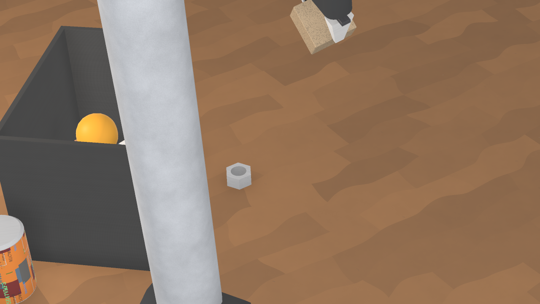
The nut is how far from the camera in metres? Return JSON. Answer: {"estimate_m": 1.57}
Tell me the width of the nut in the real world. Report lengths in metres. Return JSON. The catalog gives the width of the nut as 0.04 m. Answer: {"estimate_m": 0.04}
